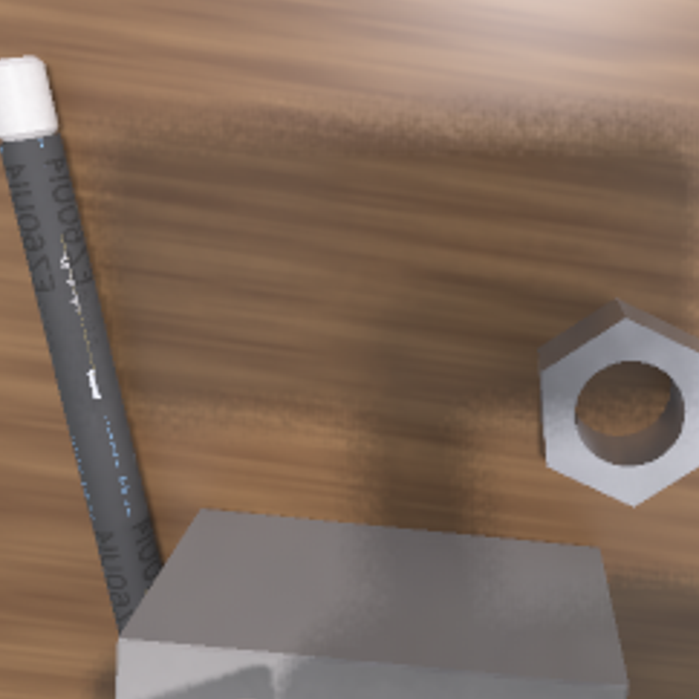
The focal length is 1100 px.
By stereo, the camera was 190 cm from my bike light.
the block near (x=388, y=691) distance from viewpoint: 14.5 cm
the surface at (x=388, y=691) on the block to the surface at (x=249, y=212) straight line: 7.4 cm
